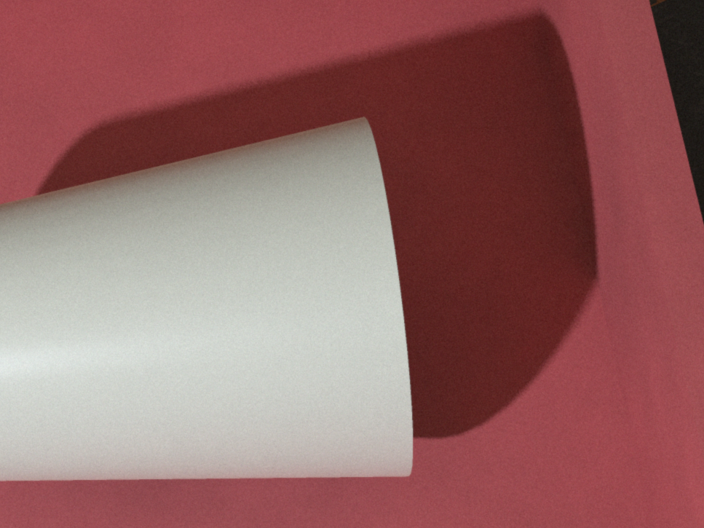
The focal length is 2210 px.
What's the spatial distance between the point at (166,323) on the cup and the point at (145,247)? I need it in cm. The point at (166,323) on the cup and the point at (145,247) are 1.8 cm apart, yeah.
1.8 cm
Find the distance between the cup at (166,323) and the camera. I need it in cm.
47.9 cm
